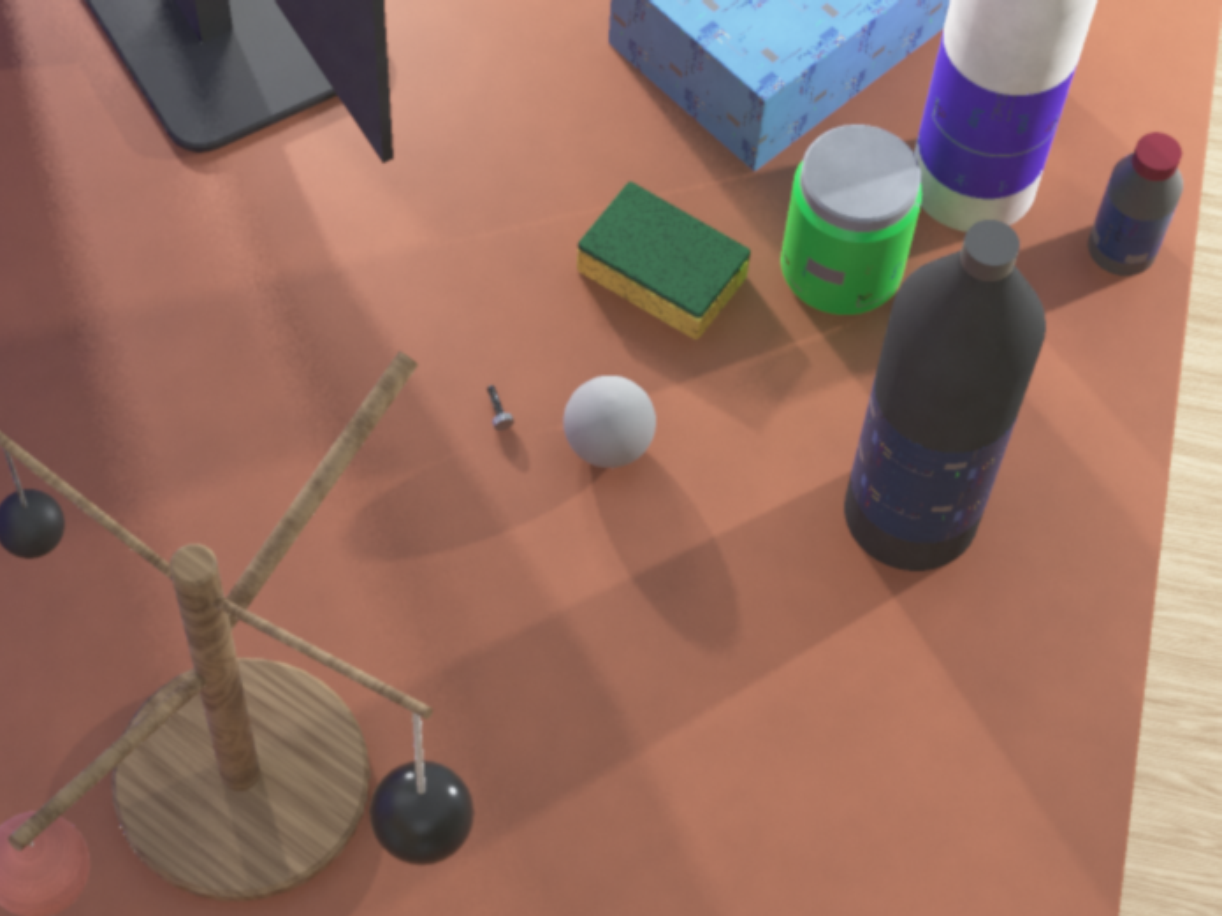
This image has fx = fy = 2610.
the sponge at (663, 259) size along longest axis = 0.11 m.
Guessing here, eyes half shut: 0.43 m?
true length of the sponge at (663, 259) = 0.11 m.
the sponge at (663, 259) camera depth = 1.75 m.
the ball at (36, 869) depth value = 1.37 m.
